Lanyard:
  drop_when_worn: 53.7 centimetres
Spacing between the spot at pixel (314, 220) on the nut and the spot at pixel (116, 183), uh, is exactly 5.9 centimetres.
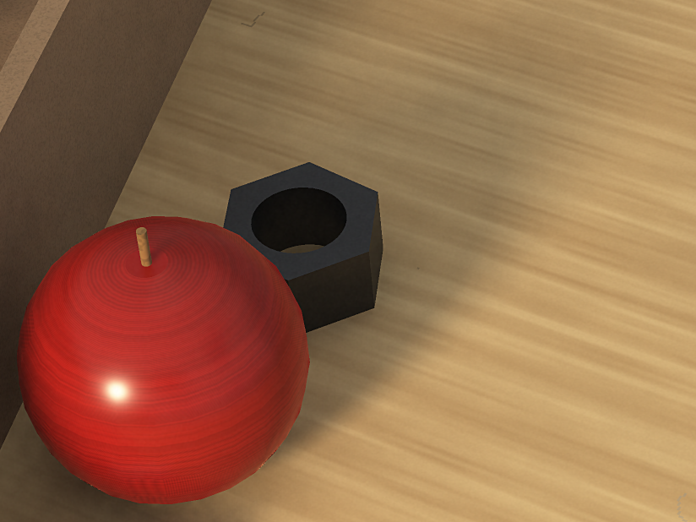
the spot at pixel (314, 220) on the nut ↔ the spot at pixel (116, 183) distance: 5.9 centimetres
